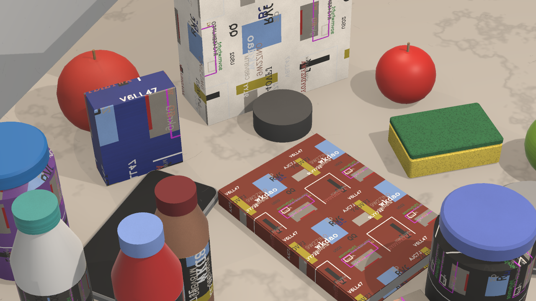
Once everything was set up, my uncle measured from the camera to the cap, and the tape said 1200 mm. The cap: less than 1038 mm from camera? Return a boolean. false
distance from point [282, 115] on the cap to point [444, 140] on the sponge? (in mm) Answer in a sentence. I get 210 mm.
